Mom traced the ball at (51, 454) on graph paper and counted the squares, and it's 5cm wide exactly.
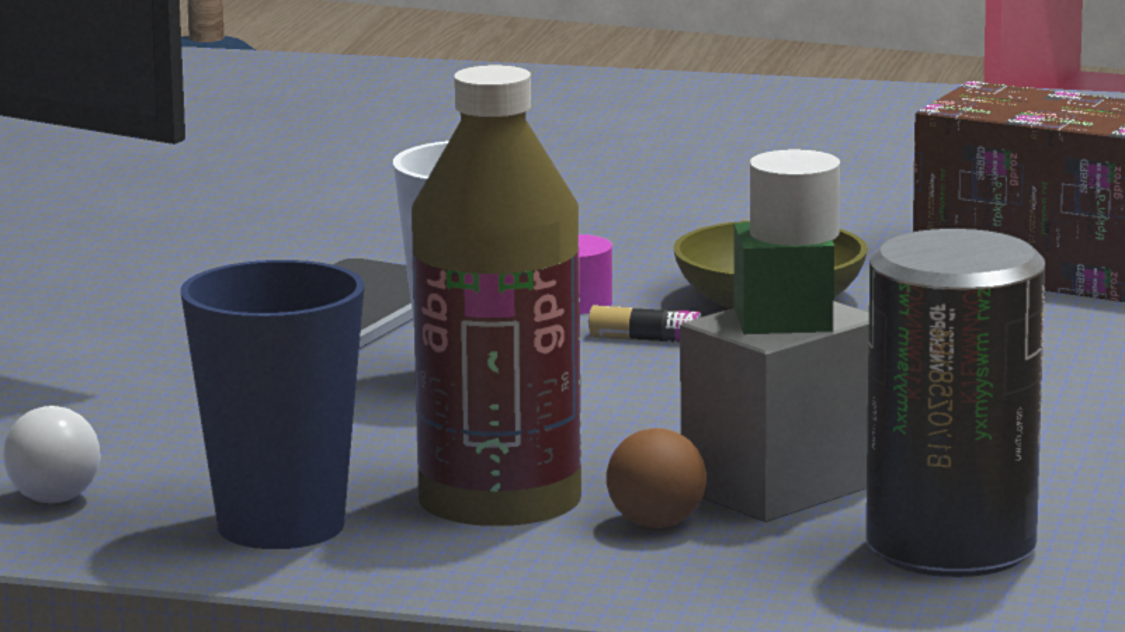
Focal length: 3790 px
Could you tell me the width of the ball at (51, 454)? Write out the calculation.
True size ~ 5.0 cm (as stated)
So the width is 5.0 cm.
